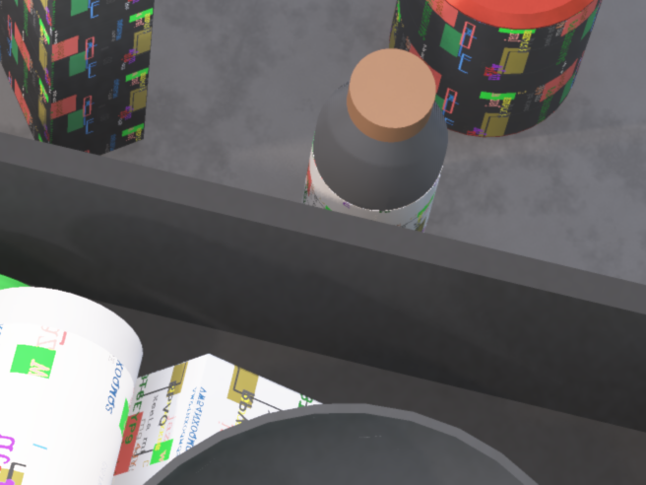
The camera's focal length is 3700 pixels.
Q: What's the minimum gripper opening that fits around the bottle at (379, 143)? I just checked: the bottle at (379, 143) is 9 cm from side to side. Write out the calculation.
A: True size = 9.0 cm (given)
Answer: 9.0 cm
